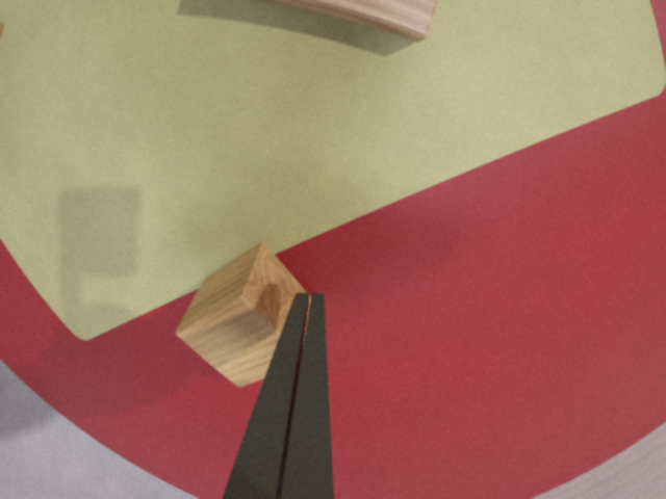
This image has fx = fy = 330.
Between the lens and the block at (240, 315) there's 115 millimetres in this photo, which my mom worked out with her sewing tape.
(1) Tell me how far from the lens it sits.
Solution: 115 millimetres, as you mentioned.
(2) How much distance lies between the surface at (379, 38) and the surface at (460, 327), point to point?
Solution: It comes to 148 millimetres.
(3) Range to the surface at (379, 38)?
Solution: The camera is 103 millimetres from the surface at (379, 38).
